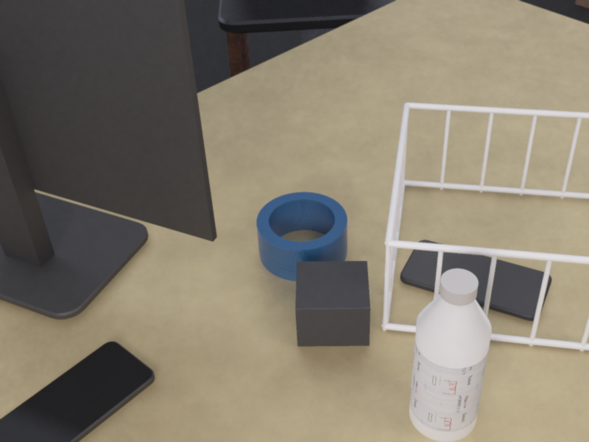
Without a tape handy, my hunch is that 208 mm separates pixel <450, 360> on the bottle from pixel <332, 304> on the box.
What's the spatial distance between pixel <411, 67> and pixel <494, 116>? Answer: ~184 mm.
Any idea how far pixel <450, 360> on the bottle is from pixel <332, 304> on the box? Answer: ~165 mm.
